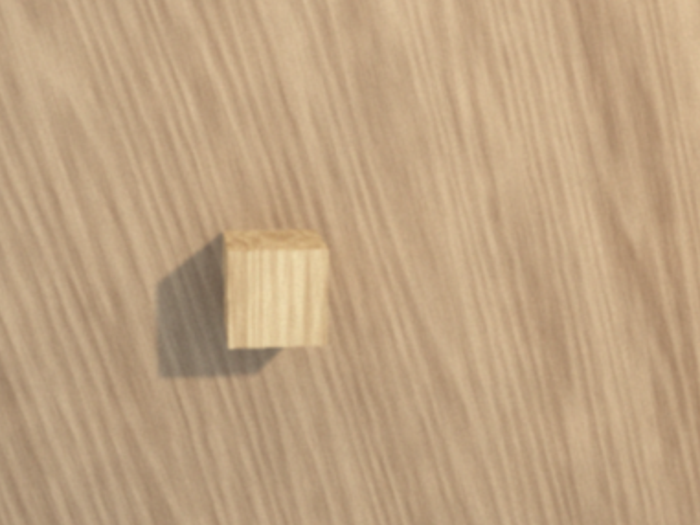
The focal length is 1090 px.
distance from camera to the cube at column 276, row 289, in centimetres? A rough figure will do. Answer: 40 centimeters.
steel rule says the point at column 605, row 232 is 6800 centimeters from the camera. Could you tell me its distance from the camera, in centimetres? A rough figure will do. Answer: About 45 centimeters, going by the photo. Is 6800 centimeters a typo?
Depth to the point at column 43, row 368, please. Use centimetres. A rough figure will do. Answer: 43 centimeters.
